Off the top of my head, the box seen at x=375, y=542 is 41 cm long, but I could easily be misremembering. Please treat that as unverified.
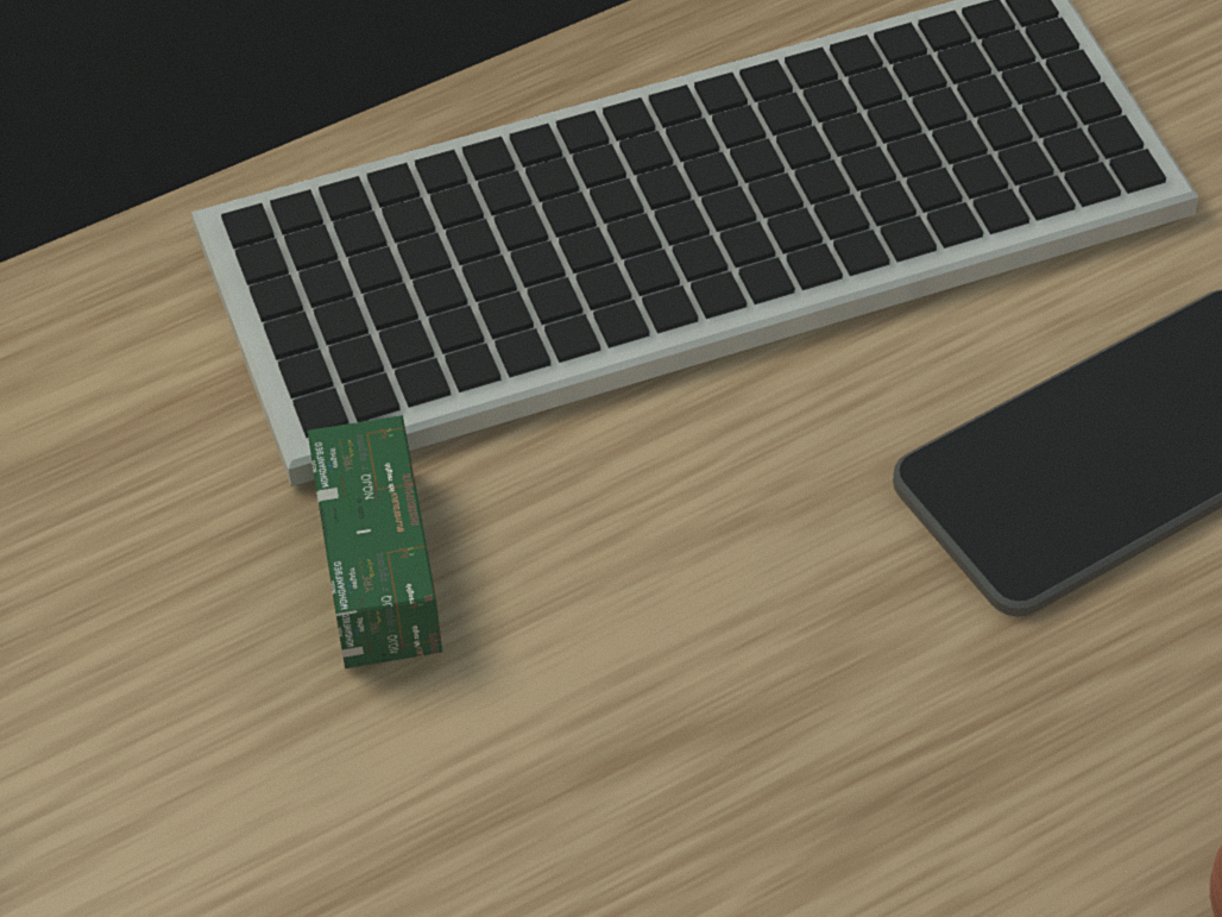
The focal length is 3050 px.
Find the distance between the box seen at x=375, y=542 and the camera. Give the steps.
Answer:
Actual size ≈ 8.5 cm
Edge pixels: (355, 423), (394, 659)
Size in the image = √((394 − 355)² + (659 − 423)²) = 239 px
Distance = focal length × actual size ÷ size in the image = 3050 × 8.5 ÷ 239 = 108.5 cm
